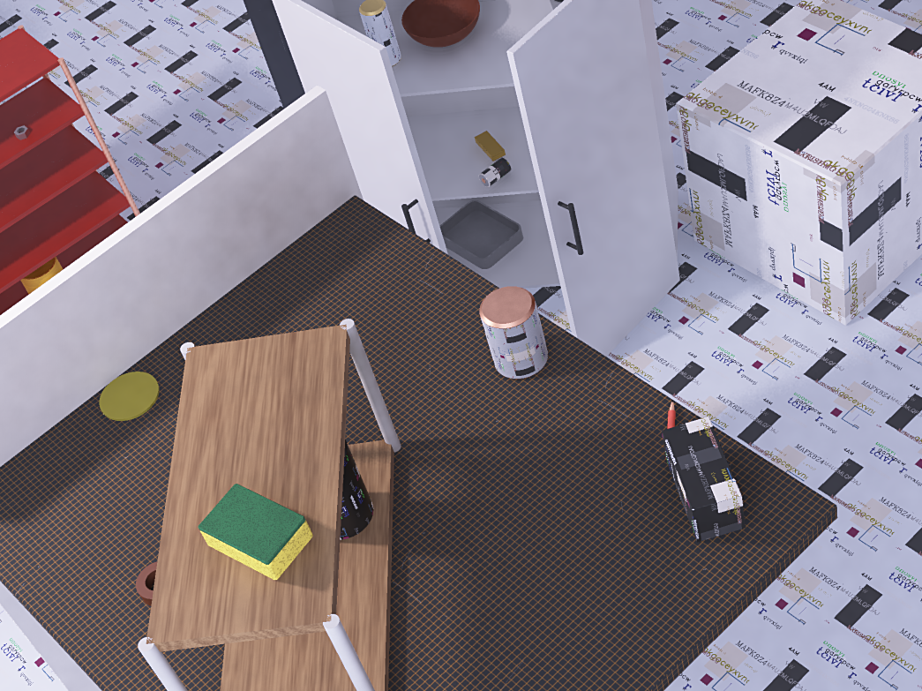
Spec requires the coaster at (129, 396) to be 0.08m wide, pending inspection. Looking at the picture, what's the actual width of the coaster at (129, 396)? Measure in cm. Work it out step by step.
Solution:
Depth ≈ 224.9 cm
Edges: (101, 410), (156, 382)
Size in the image = sqrt((156 - 101)^2 + (410 - 382)^2) = 62 px
Focal length ≈ 1600 px
Actual size = depth * size in the image / focal length = 224.9 * 62 / 1600 = 8.7 cm
